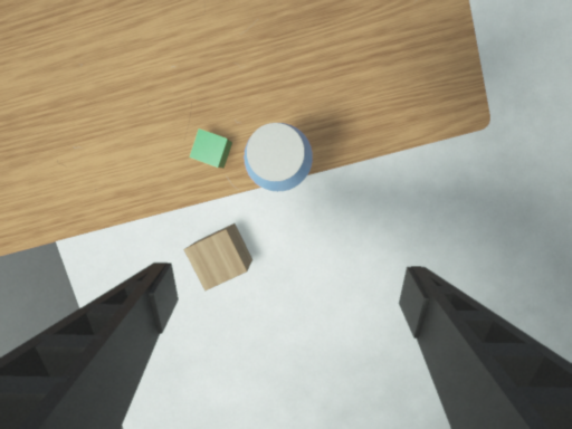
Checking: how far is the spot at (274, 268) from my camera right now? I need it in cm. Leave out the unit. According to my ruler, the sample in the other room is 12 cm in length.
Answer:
29.8
